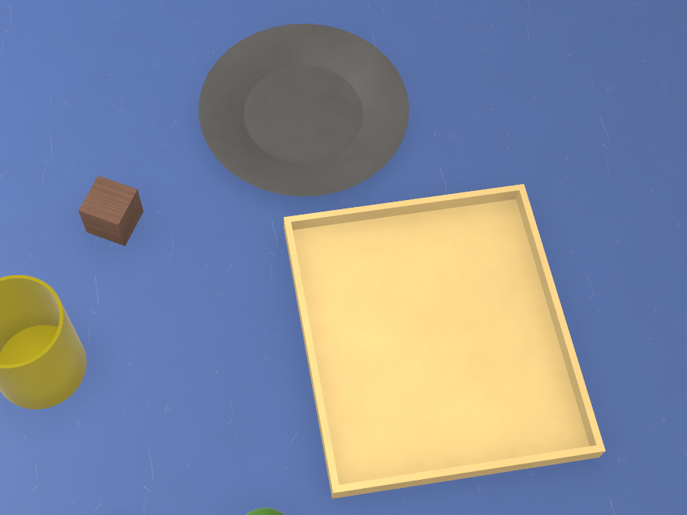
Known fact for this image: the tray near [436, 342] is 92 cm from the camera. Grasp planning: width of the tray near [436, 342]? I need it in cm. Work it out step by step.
Distance = 92.0 cm (from the question)
Opposite edges: (307, 361), (563, 315)
Size in pixels = √((563 − 307)² + (361 − 315)²) = 260 px
Focal length ≈ 980 px
Physical size = distance × size in pixels / focal length = 92.0 × 260 / 980 = 24.4 cm
